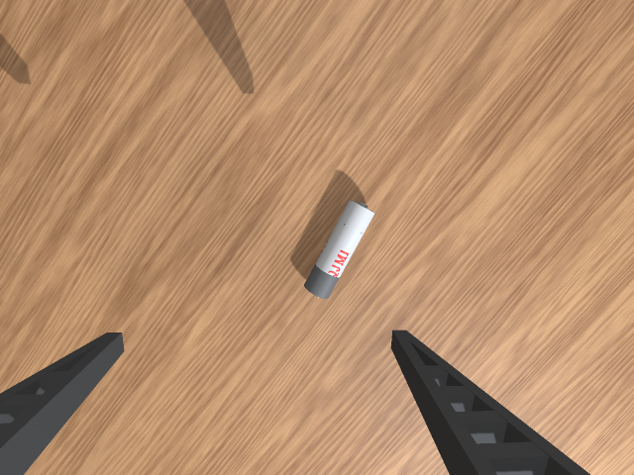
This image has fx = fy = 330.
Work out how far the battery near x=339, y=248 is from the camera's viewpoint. The camera sees the battery near x=339, y=248 at a depth of 0.16 meters.
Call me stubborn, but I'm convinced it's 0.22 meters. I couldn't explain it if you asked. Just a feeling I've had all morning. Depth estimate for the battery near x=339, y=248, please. Measured from the camera, the battery near x=339, y=248 is 0.16 meters away.
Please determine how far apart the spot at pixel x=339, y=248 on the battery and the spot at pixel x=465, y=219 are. The vector from the spot at pixel x=339, y=248 on the battery to the spot at pixel x=465, y=219 has a length of 0.071 meters.
